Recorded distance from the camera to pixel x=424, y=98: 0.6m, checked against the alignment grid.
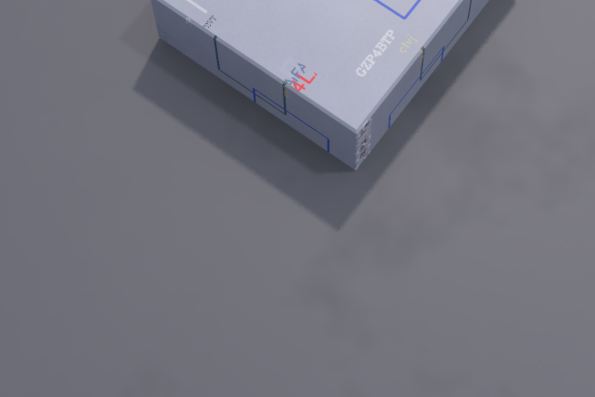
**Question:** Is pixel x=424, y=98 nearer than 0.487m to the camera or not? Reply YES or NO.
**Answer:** NO

